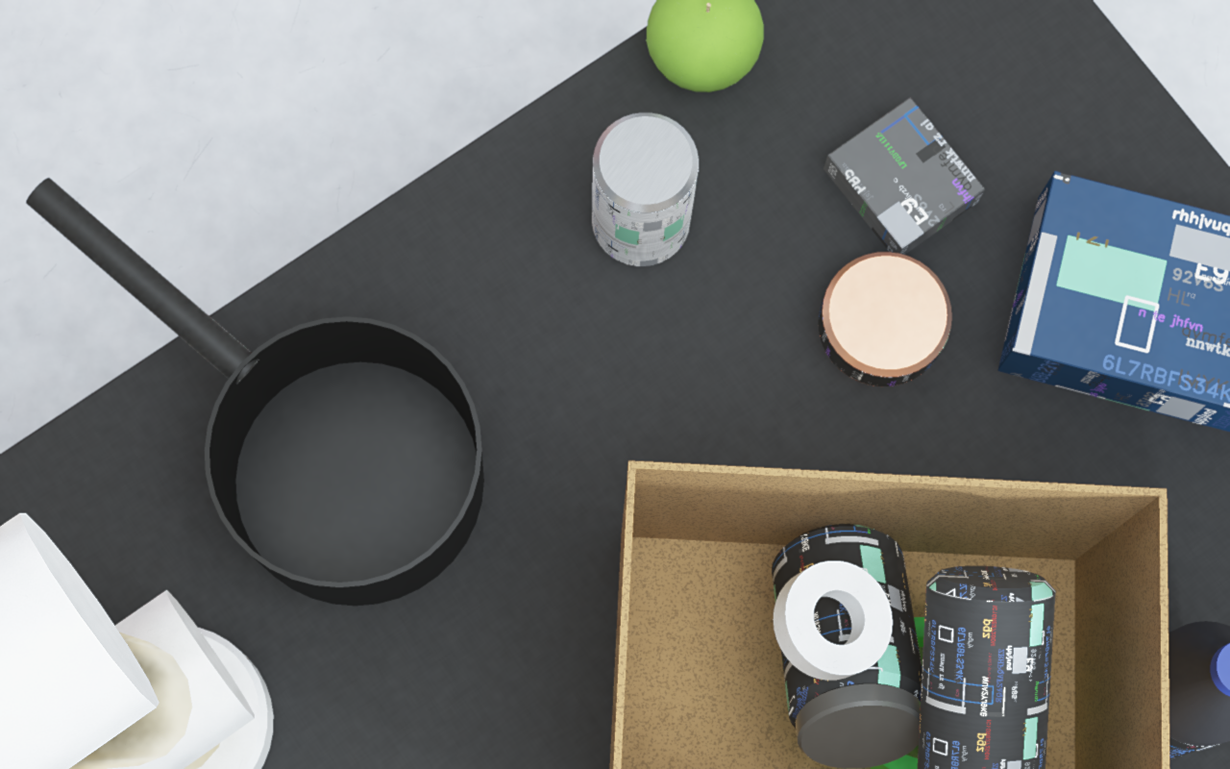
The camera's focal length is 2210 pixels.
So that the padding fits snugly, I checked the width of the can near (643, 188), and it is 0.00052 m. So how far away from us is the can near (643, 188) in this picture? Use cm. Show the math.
0.00052 m can't be right, so I'll go by the picture.
Actual span ≈ 6.3 cm
Opposite edges: (593, 188), (694, 190)
Apparent span = √((694 - 593)² + (190 - 188)²) = 101 px
Depth = focal length · actual span / apparent span = 2210 · 6.3 / 101 = 137.9 cm
